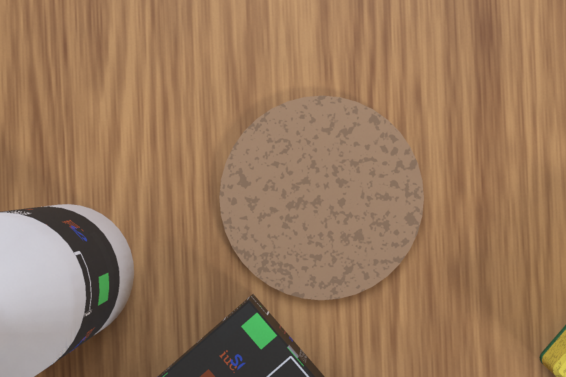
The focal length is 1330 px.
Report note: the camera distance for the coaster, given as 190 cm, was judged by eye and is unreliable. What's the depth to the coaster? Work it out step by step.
Real span: about 8.9 cm
Edge pixels: (249, 269), (393, 126)
Apparent span = sqrt((393 - 249)^2 + (269 - 126)^2) = 203 px
Distance = focal length * real span / apparent span = 1330 * 8.9 / 203 = 58.3 cm
